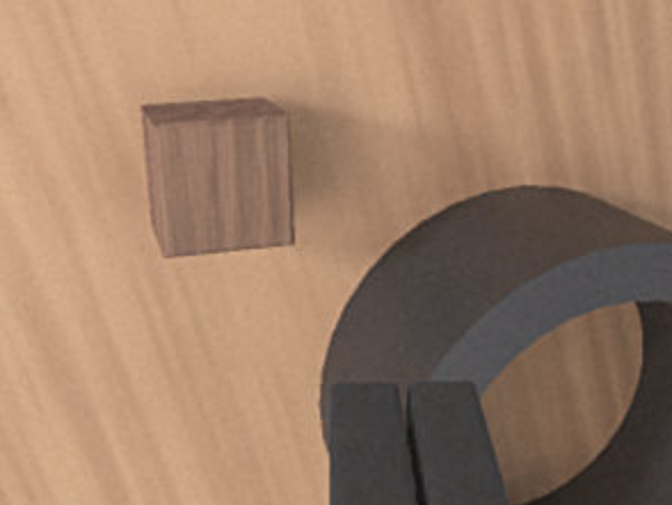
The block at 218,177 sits 17.5 cm from the camera.
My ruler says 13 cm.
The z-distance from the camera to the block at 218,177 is 13 cm.
